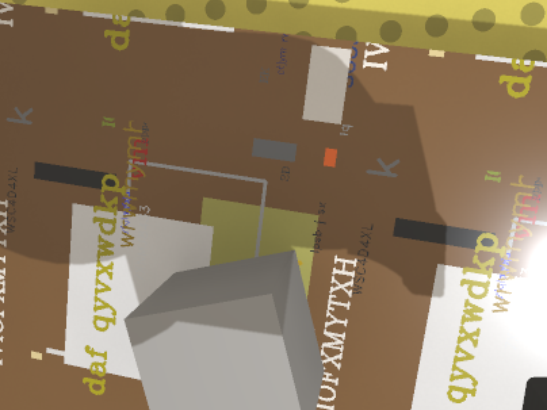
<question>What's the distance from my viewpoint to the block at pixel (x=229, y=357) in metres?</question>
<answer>The camera depth at the block at pixel (x=229, y=357) is 0.14 meters.</answer>
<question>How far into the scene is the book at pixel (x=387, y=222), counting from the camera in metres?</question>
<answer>The book at pixel (x=387, y=222) is at a depth of 0.164 meters.</answer>
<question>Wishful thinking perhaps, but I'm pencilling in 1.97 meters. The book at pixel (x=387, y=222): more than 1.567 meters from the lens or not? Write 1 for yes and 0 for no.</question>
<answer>0</answer>
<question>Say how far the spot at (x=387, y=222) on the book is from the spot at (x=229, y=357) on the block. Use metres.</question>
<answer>Measured in 3D, the distance from the spot at (x=387, y=222) on the book to the spot at (x=229, y=357) on the block is 0.055 meters.</answer>
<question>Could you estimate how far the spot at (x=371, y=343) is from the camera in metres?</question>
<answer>The spot at (x=371, y=343) is at a depth of 0.172 meters.</answer>
